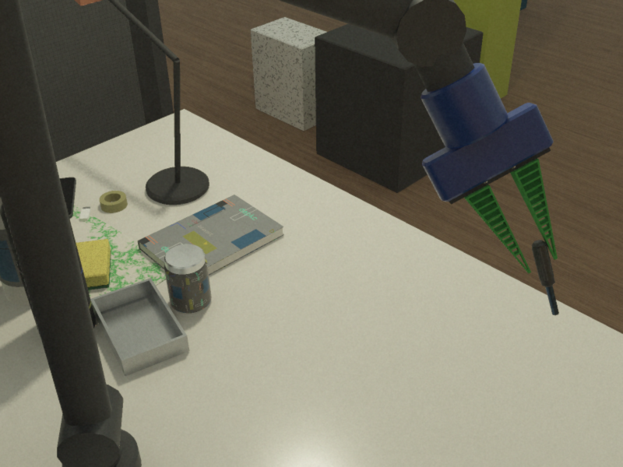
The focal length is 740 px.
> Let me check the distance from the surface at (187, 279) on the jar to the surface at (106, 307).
15.6 cm
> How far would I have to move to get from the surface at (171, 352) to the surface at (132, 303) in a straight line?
14.8 cm
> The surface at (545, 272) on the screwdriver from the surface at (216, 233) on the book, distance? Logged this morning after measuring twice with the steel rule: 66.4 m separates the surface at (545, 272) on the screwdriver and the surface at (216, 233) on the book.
About 66.4 cm, going by the photo. Is 66.4 m a typo?
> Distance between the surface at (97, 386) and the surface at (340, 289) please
50.1 cm
